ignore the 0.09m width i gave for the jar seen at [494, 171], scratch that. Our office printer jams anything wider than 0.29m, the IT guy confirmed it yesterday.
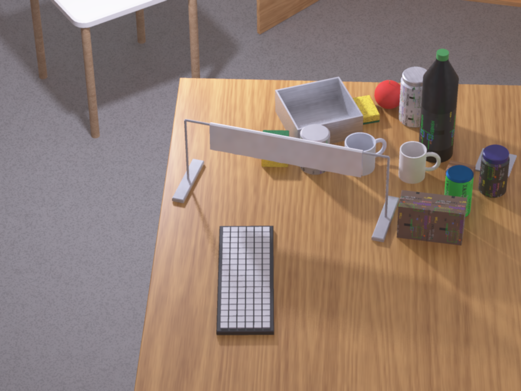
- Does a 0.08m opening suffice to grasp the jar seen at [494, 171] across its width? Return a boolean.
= true
